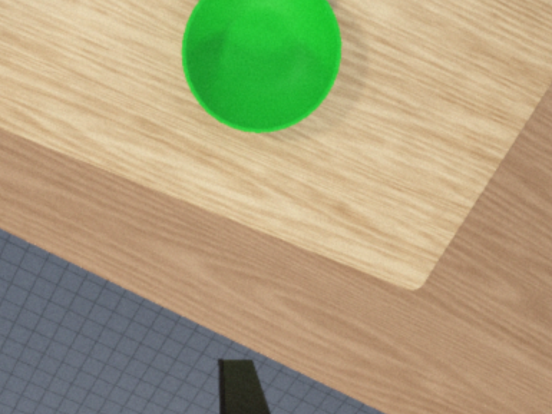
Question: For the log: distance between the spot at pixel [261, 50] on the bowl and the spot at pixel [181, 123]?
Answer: 8.6 centimeters

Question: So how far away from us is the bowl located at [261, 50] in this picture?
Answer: 37 centimeters

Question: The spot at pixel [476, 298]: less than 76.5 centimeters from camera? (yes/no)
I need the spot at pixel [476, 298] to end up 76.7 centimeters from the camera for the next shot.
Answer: Yes

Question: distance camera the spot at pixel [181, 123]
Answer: 38.7 centimeters

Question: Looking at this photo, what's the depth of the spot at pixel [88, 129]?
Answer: 37.9 centimeters

